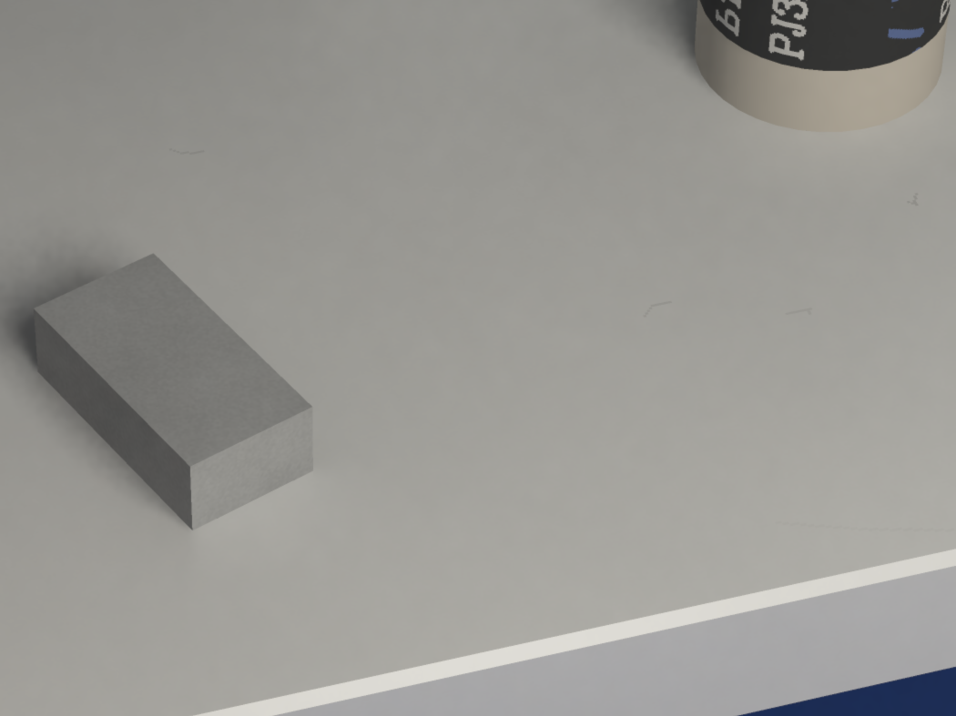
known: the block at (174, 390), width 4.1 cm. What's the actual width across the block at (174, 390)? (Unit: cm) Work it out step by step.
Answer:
Actual size ≈ 4.1 cm (your figure)
There's nothing to calculate: the width is 4.1 cm.
